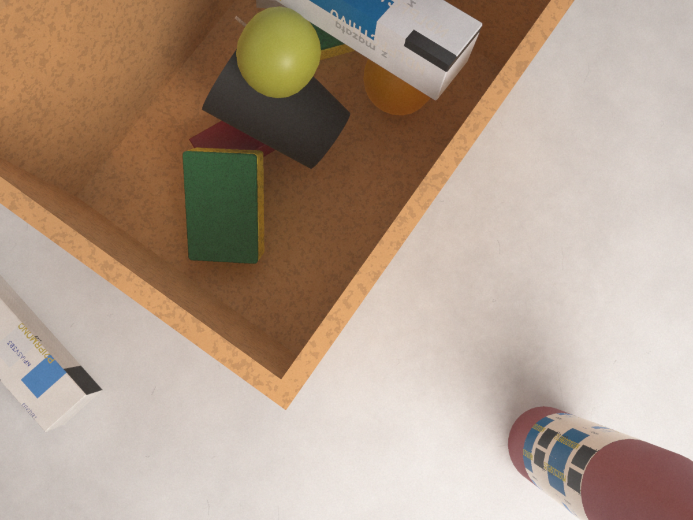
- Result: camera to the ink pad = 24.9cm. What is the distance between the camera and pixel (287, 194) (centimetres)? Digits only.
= 54.5
